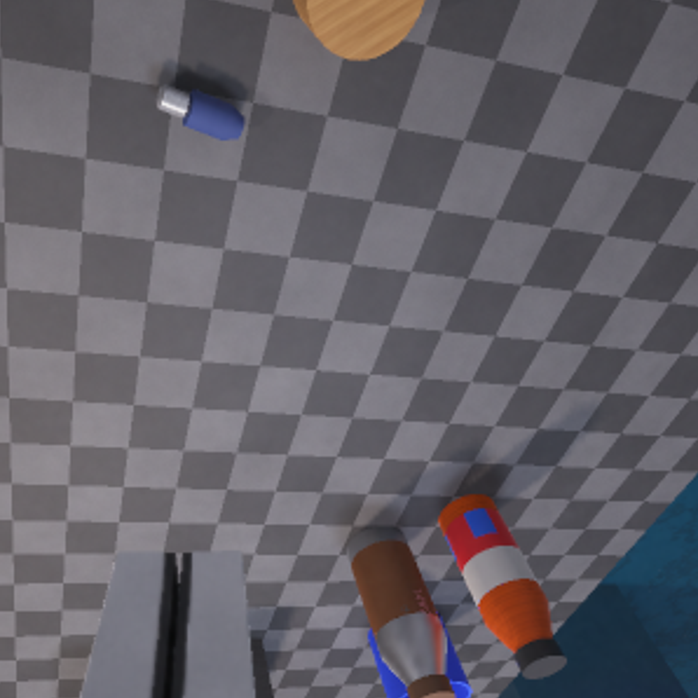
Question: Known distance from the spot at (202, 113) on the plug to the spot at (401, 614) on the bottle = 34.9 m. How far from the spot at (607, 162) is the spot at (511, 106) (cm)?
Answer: 6.9 centimeters

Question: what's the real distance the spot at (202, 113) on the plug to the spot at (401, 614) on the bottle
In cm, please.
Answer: I think there's been a mix-up: it looks like 34.9 centimeters, not 34.9 m.

